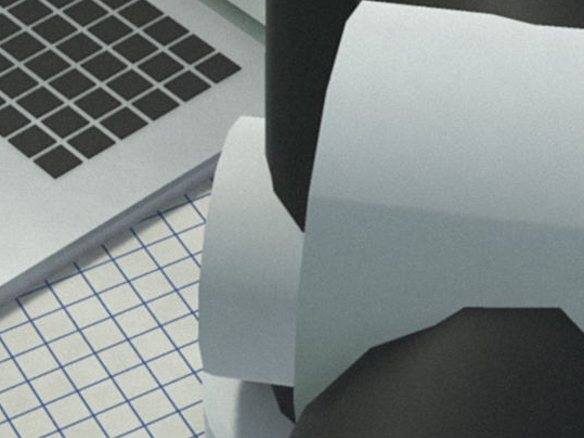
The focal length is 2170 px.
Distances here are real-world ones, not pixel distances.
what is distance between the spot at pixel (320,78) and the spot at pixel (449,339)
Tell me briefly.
approx 12.6 in
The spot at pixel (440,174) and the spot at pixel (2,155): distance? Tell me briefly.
roughly 23.1 in
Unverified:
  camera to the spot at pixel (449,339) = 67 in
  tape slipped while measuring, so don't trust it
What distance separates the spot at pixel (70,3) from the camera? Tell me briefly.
41.7 in from the camera.
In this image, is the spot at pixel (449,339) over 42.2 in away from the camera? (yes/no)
No
